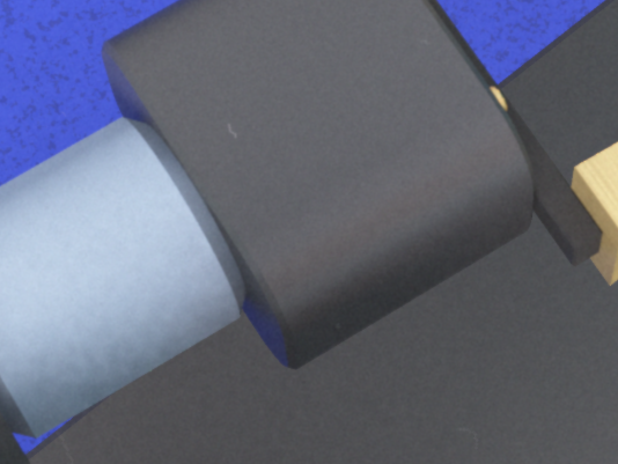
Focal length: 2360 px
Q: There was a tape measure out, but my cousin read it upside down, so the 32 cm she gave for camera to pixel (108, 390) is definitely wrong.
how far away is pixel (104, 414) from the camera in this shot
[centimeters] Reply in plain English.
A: Looks like 58.5 cm.
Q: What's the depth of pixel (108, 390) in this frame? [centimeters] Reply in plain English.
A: That's 40.7 cm.
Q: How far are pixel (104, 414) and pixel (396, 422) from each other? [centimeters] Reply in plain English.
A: My estimate is 7.2 cm.
